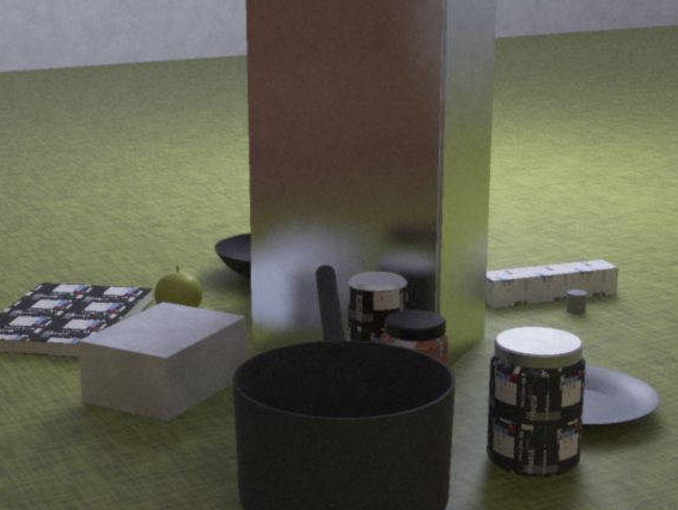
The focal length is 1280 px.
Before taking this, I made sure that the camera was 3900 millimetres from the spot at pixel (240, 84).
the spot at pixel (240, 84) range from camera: 3900 millimetres.
